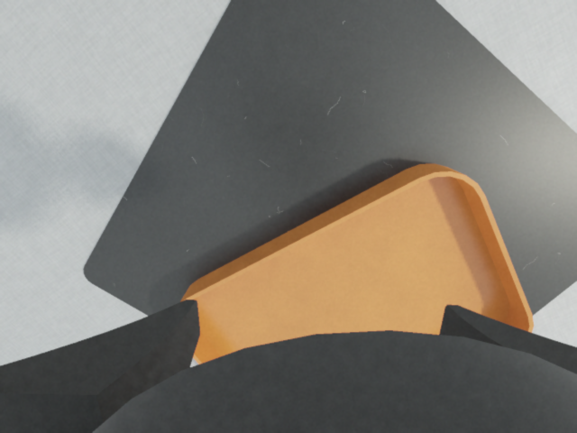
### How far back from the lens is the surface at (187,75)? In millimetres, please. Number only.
190

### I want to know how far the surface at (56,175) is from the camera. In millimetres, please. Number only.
216

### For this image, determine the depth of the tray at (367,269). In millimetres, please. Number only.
227

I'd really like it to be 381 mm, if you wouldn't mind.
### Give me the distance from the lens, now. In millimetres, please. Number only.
227

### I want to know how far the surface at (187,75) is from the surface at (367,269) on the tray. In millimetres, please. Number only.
177

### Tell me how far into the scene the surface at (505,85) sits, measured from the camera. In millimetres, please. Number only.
184

